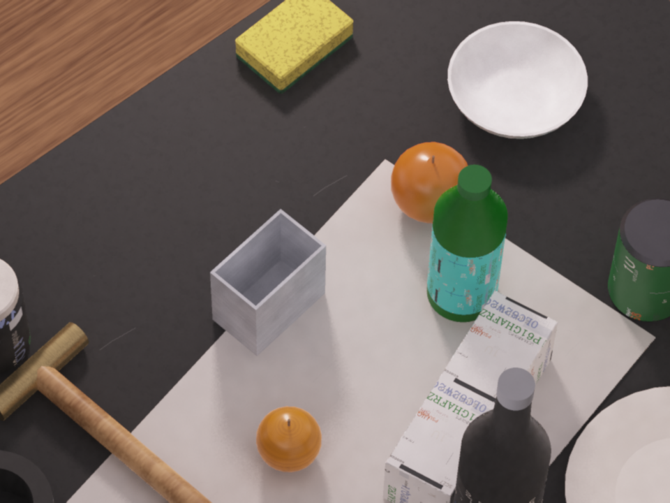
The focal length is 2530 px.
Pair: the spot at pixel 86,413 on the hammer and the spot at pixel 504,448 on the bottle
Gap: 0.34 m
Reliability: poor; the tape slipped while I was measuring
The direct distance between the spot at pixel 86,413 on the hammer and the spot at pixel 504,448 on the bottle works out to 0.44 m.
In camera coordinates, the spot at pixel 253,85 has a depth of 2.54 m.
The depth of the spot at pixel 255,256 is 2.37 m.
